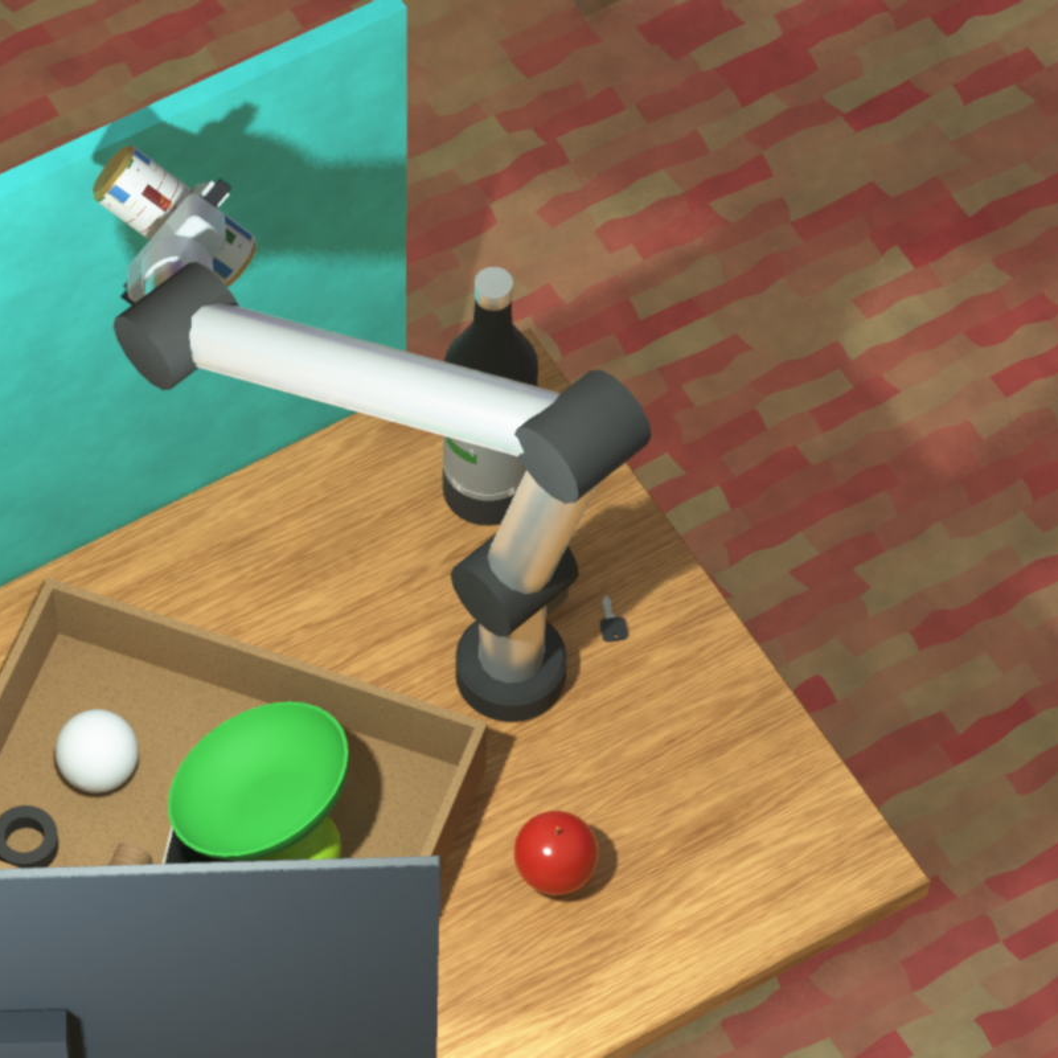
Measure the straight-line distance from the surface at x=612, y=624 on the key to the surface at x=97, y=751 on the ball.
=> It comes to 0.45 m.
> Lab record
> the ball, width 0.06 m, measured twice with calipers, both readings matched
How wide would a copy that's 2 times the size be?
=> That comes to 0.12 m.
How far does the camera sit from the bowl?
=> 3.38 m.
